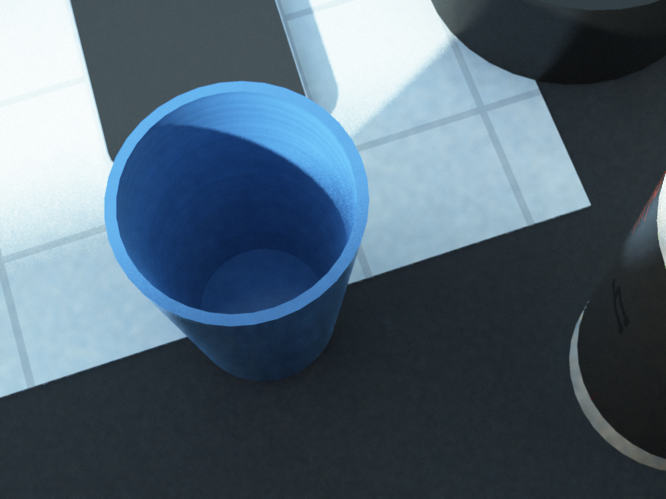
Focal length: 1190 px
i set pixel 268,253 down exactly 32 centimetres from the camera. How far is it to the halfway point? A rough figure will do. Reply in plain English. Going by the figure you gave, it's 16 centimetres.
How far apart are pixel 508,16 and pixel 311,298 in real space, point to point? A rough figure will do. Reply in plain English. 12 centimetres
